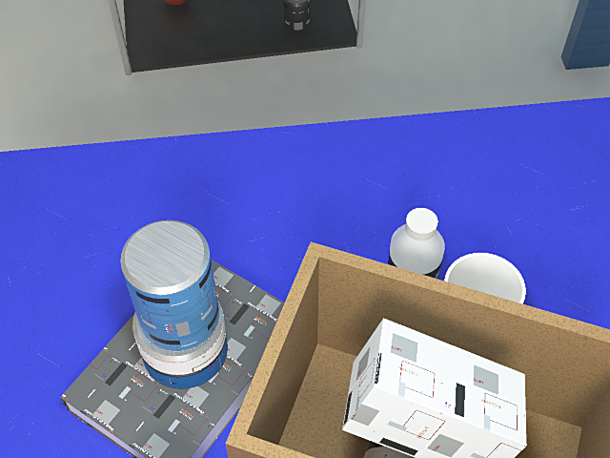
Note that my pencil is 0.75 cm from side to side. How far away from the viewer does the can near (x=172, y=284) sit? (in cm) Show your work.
True span ≈ 7.0 cm
Edge pixels: (129, 294), (212, 277)
Span in pixels = sqrt((212 - 129)^2 + (294 - 277)^2) = 85 px
Focal length ≈ 890 px
Distance = focal length * true span / span in pixels = 890 * 7.0 / 85 = 73.3 cm
